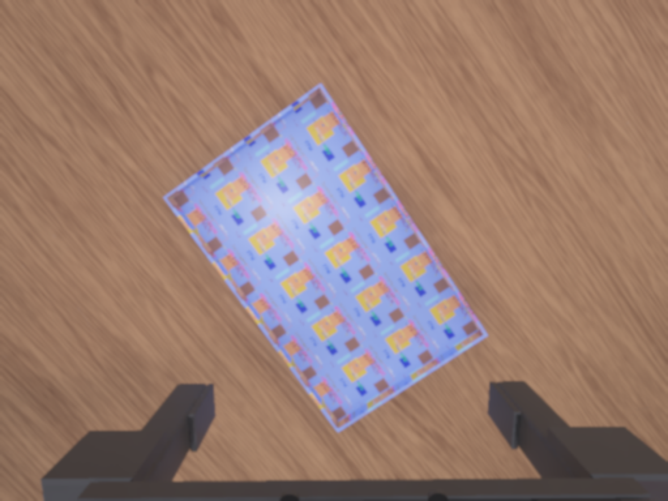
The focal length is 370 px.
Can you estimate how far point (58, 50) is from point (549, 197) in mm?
490
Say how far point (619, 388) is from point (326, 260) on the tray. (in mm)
337
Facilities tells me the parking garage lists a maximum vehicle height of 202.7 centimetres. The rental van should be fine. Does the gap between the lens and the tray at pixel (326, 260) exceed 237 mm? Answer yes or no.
Yes.
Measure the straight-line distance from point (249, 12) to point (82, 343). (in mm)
367
